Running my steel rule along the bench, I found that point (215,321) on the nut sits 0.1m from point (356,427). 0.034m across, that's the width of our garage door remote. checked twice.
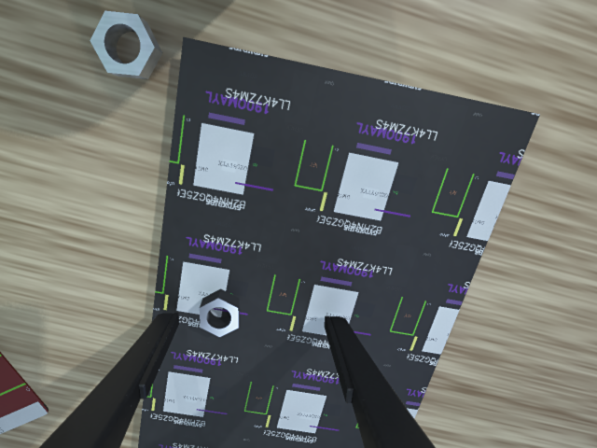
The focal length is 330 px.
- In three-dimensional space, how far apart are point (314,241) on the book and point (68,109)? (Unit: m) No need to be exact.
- 0.12m
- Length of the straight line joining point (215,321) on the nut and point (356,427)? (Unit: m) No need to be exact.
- 0.1m
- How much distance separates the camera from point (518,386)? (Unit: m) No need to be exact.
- 0.2m
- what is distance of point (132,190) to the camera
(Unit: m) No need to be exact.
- 0.14m
